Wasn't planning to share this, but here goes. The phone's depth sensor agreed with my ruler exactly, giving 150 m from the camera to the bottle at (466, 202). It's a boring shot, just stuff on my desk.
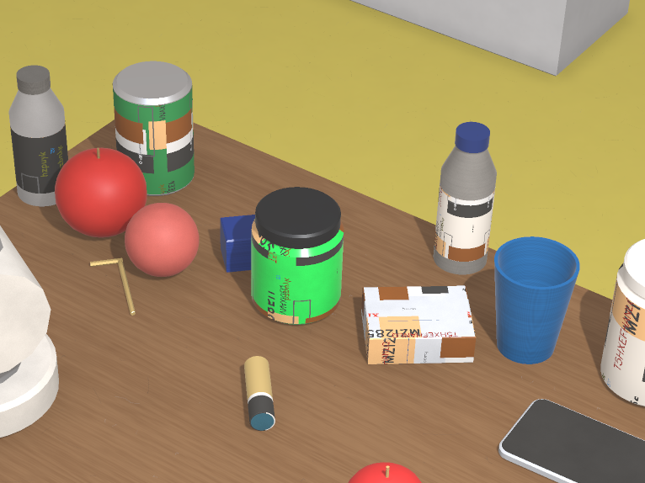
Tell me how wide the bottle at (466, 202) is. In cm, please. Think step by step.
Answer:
150 m can't be right, so I'll go by the picture.
Depth ≈ 150.8 cm
Endpoints: (439, 195), (493, 200)
Apparent size = √((493 − 439)² + (200 − 195)²) = 54 px
Focal length ≈ 1690 px
Physical size = depth × apparent size ÷ focal length = 150.8 × 54 ÷ 1690 = 4.8 cm
